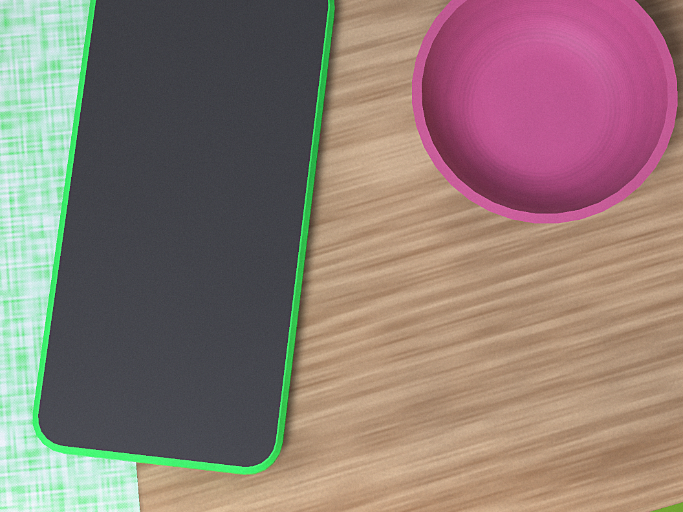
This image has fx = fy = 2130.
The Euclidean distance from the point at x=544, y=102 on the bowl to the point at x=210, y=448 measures 150 mm.
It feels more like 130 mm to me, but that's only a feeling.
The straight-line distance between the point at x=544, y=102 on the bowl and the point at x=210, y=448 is 150 mm.
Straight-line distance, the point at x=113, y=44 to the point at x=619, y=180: 162 mm.
